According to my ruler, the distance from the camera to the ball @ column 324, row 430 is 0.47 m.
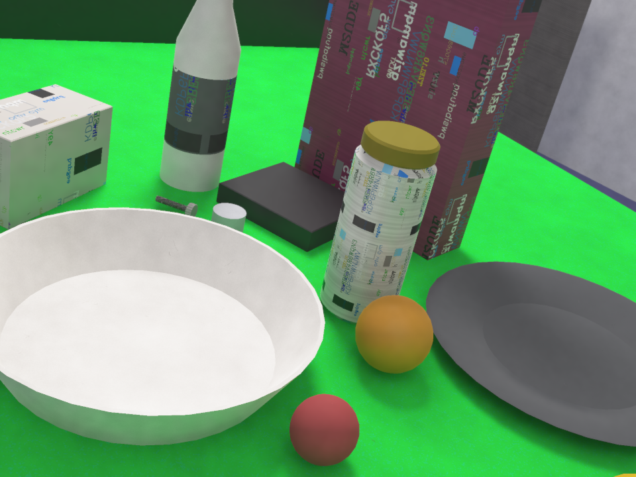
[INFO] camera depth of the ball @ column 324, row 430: 0.47 m
